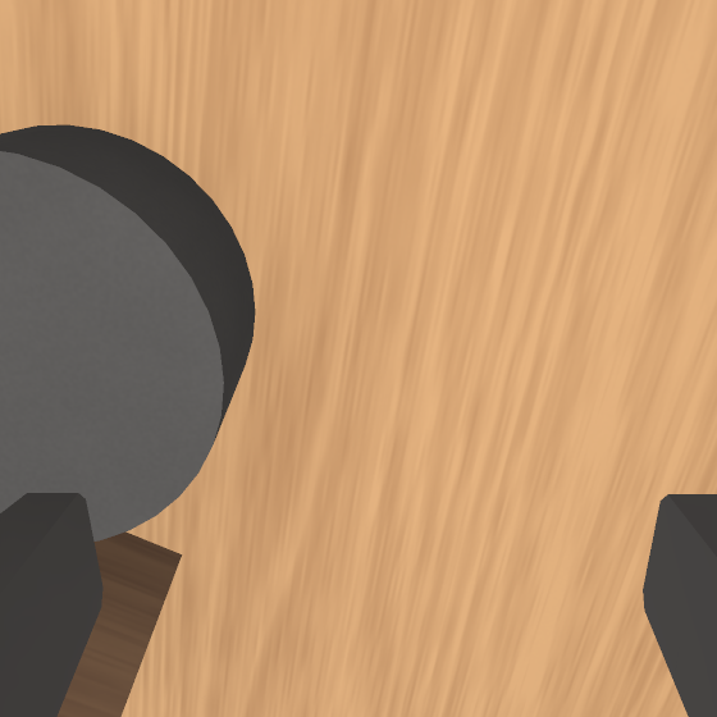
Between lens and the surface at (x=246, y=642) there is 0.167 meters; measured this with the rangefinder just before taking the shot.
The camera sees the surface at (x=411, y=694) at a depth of 0.173 meters.
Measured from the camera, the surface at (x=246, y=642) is 0.167 meters away.
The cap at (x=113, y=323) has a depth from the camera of 0.103 meters.
